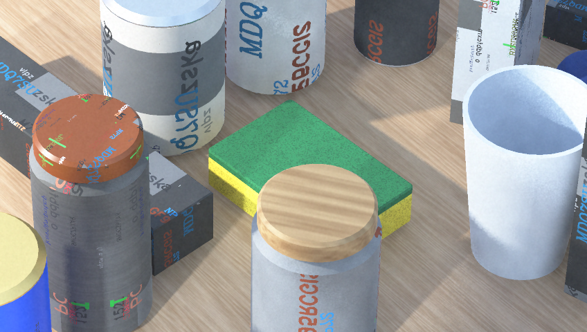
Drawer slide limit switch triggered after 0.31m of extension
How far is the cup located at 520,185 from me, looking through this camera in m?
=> 1.41
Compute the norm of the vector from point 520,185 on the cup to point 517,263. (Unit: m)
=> 0.07
